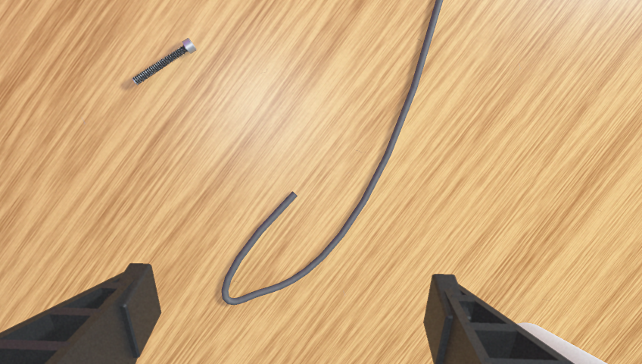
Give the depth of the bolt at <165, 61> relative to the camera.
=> 9 in
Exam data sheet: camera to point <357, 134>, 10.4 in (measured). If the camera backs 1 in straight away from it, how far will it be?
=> 11.4 in
